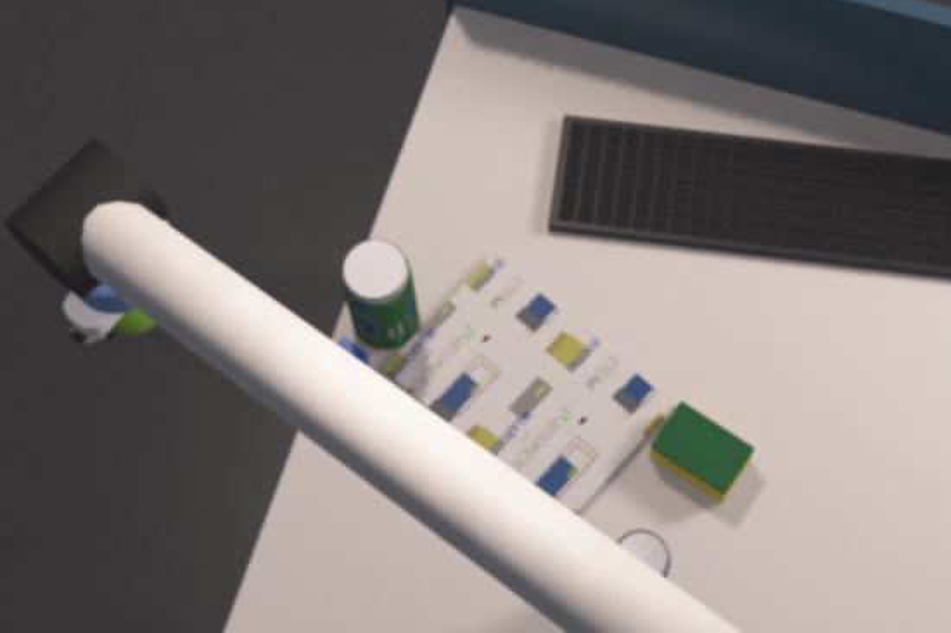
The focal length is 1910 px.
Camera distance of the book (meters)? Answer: 1.88
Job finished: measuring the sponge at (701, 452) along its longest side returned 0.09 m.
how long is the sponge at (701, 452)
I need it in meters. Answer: 0.09
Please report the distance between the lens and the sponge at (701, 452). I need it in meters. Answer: 1.88
